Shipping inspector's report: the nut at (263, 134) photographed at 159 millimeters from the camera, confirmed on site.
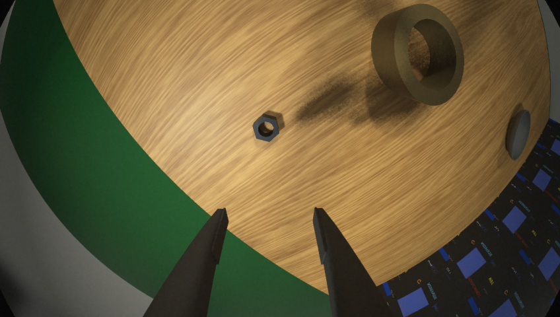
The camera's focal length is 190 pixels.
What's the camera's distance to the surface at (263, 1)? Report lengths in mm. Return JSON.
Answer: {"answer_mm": 114}
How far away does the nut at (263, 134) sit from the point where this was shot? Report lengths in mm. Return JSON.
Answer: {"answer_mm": 159}
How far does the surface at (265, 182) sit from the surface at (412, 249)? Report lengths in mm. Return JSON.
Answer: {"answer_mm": 301}
